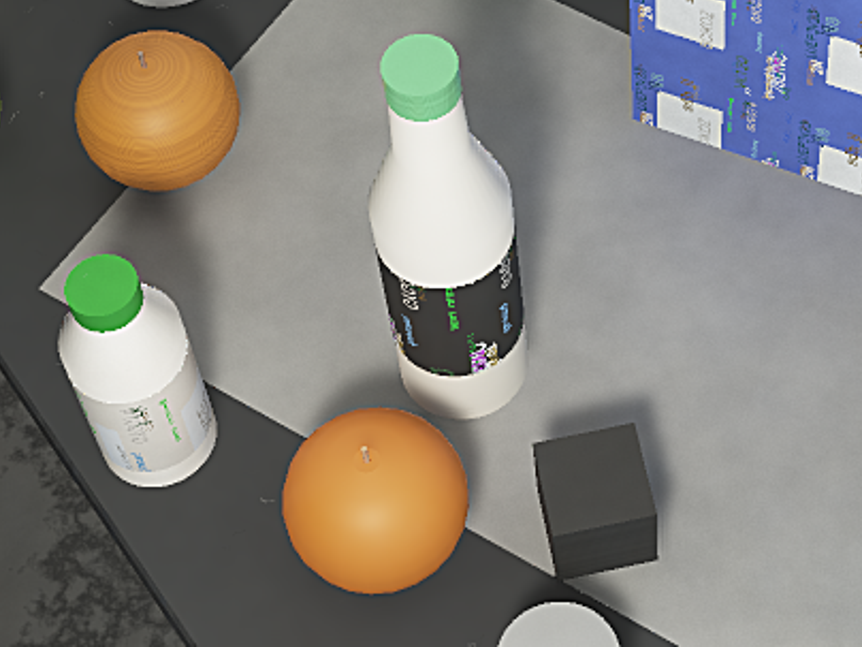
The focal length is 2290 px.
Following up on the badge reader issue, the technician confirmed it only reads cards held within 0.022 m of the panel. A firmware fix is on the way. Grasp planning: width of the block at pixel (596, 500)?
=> The block at pixel (596, 500): about 0.047 m.
